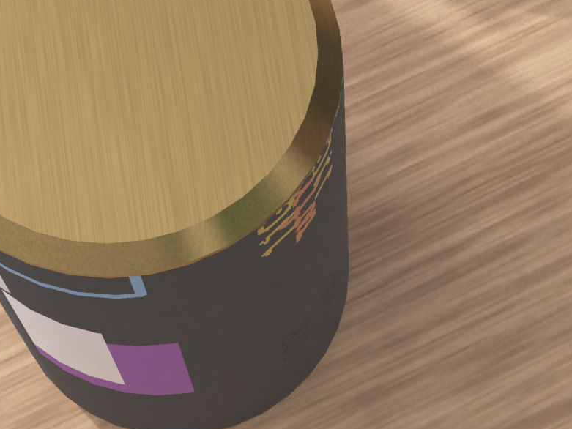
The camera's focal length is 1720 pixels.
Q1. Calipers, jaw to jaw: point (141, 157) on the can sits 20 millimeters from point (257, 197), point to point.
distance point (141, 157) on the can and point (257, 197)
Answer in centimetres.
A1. 2 centimetres

